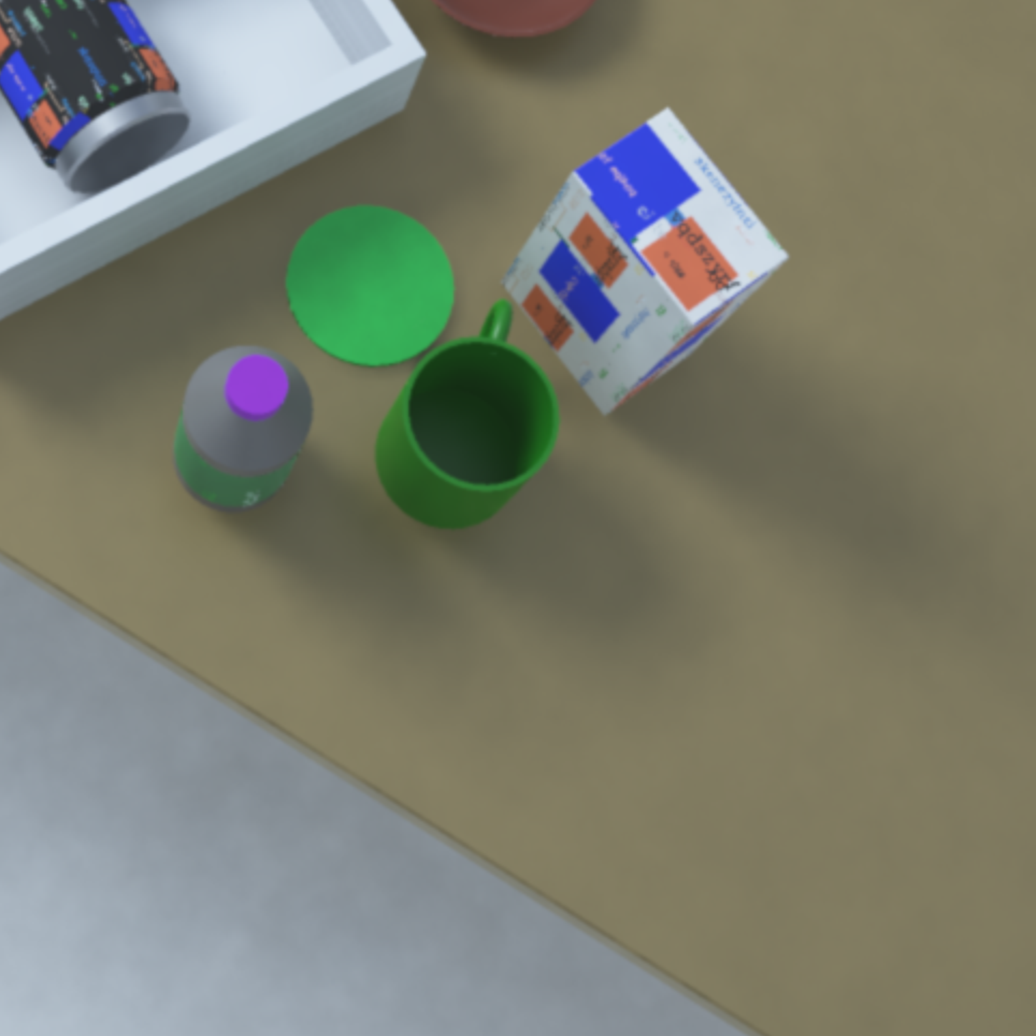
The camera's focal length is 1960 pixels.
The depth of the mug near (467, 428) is 110.5 centimetres.
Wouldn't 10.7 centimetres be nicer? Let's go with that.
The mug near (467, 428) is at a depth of 110.5 centimetres.
